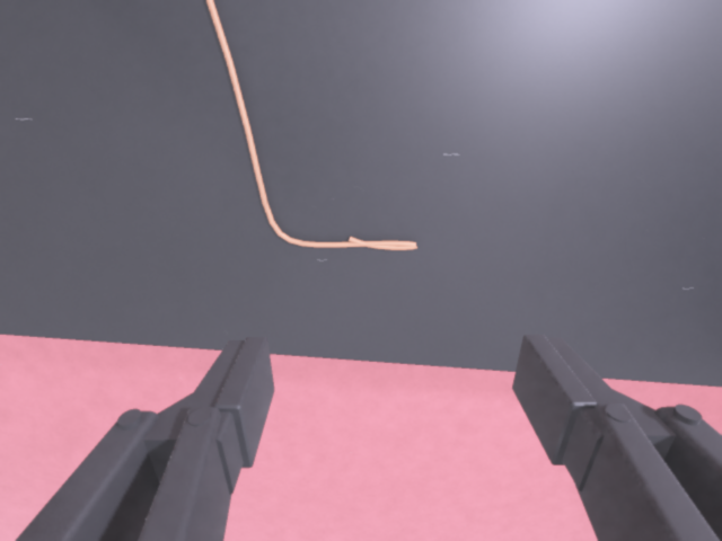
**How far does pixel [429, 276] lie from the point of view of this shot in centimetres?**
39.5 centimeters

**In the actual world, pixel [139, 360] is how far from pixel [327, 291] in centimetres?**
109.9 centimeters

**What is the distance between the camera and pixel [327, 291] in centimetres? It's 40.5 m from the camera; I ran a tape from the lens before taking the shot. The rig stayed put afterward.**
That 40.5 m doesn't fit this picture. I'd estimate 40.5 centimeters.

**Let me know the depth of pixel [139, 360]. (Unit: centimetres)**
120.7 centimeters

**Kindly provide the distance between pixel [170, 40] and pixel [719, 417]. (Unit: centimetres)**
184.8 centimeters

